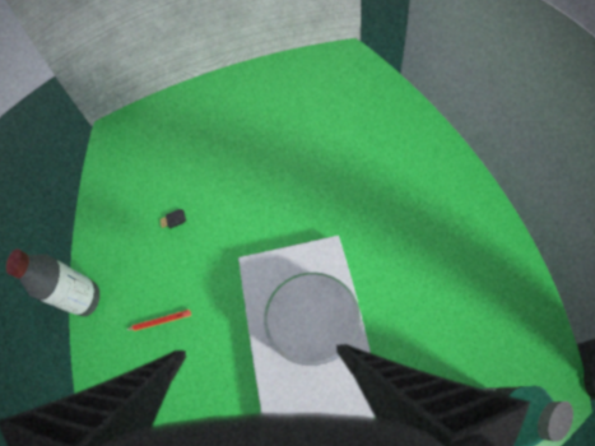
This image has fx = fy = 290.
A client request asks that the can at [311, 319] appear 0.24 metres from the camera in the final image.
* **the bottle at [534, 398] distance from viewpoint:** 0.14 metres
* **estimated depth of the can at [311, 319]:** 0.23 metres
